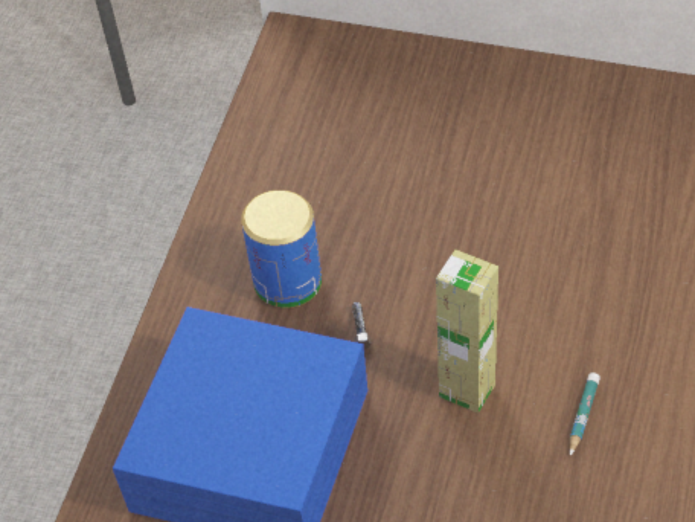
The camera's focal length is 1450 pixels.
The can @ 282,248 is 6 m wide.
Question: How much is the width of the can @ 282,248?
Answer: It looks closer to 0.07 m, so I'd double-check that 6 m.

